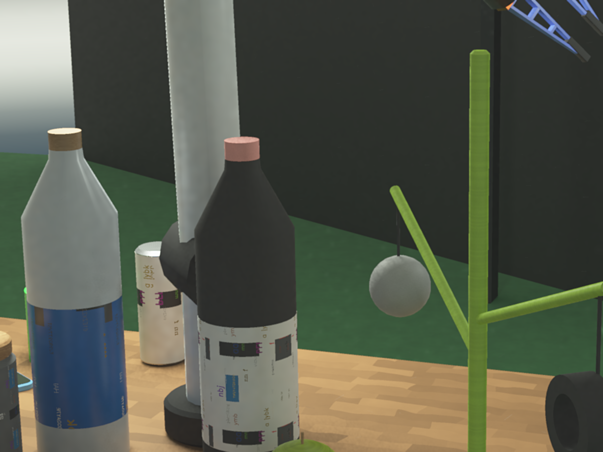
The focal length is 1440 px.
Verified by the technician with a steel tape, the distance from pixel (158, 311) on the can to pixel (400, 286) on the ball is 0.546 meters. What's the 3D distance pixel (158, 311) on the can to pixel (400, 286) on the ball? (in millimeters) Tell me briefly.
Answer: From what you told me, 546 millimeters.
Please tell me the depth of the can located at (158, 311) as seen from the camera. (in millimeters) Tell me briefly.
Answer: The depth is 1589 millimeters.
